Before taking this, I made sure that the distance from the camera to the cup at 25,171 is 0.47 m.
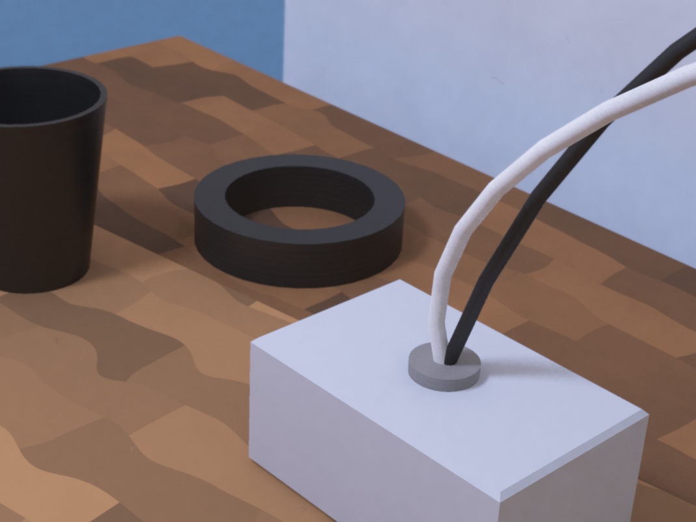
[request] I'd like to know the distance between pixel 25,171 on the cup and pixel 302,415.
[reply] about 0.151 m
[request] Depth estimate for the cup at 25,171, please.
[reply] 0.47 m
